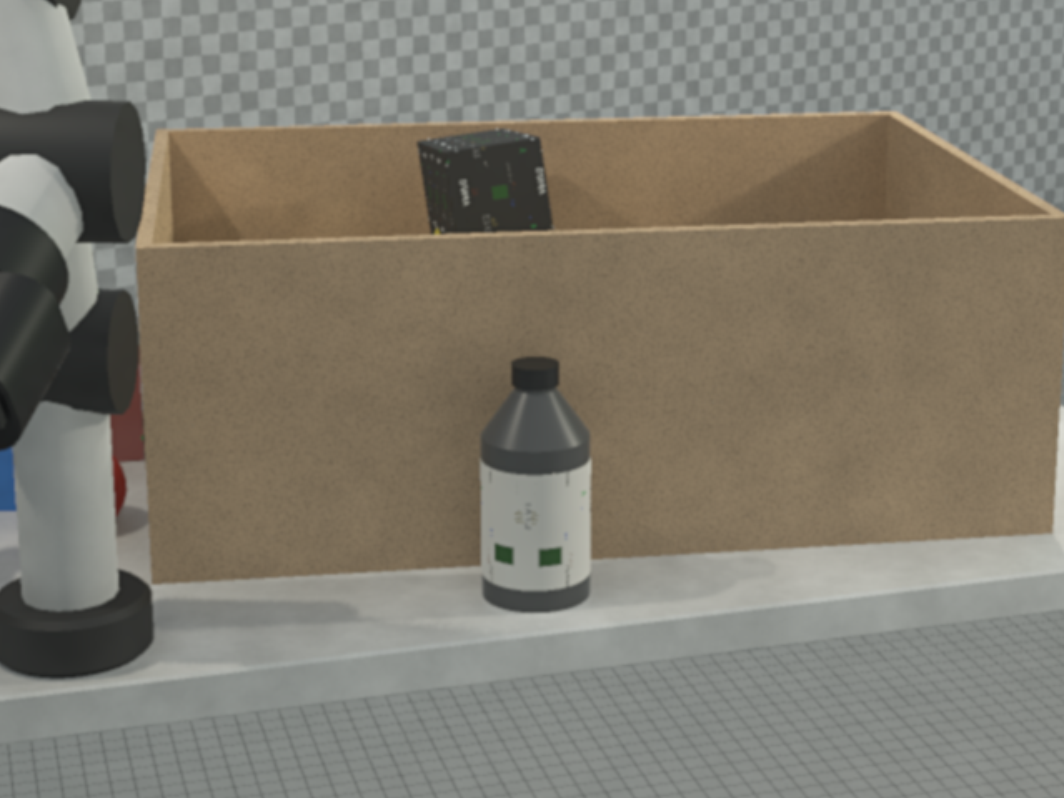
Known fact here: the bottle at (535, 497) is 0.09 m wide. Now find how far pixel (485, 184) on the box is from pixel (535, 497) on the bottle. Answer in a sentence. The straight-line distance between pixel (535, 497) on the bottle and pixel (485, 184) on the box is 0.36 m.
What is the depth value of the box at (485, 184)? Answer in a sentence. The camera is separated from the box at (485, 184) by 2.07 m.
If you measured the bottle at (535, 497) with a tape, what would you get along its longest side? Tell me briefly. Along its longest axis, the bottle at (535, 497) measures 0.21 m.
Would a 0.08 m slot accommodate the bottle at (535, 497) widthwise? No.
